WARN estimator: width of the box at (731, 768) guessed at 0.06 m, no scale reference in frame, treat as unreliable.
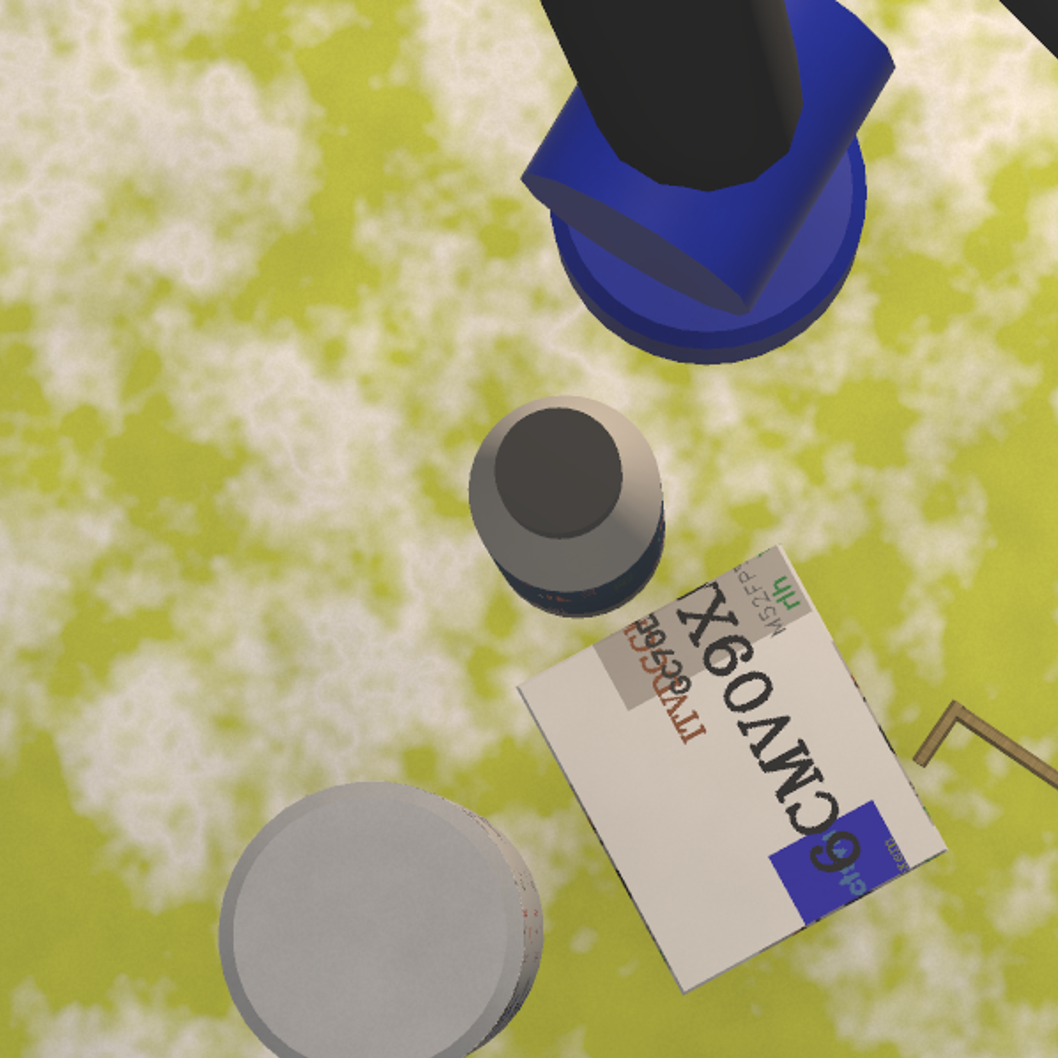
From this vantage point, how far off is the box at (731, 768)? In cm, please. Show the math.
Physical span ≈ 7.9 cm
Edge pixels: (600, 840), (862, 697)
Span in pixels = √((862 - 600)² + (840 - 697)²) = 298 px
Focal length ≈ 3490 px
Distance from the camera = focal length · physical span / span in pixels = 3490 · 7.9 / 298 = 92.5 cm
